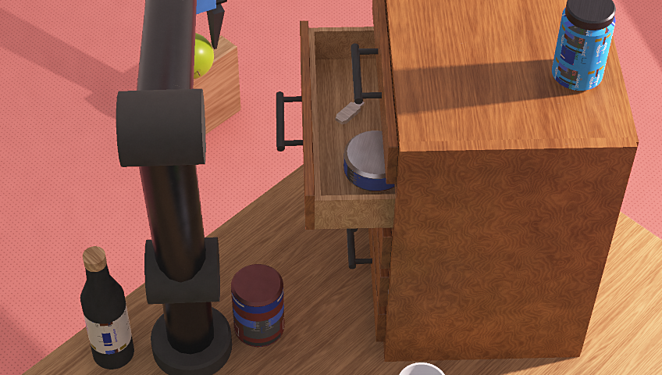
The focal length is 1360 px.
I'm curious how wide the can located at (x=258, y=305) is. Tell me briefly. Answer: Approximately 7 cm.
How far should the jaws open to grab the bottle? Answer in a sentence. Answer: That'd be about 6 cm.
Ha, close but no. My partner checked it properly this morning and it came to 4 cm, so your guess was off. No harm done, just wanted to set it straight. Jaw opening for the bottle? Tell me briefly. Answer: 4 cm wide.
